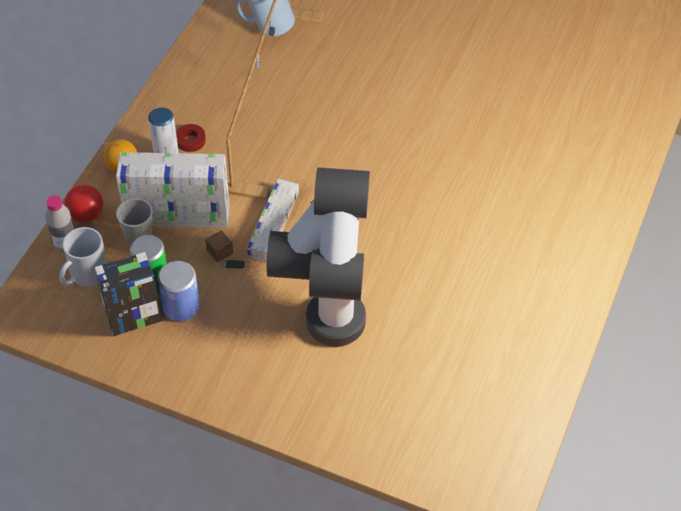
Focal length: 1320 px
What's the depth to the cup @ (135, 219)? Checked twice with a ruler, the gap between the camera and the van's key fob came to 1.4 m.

Somewhere near 2.71 m.

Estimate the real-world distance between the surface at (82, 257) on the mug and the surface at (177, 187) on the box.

That's roughly 0.25 m.

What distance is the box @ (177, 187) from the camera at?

The camera is 2.65 m from the box @ (177, 187).

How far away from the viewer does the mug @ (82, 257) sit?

2.7 m from the camera.

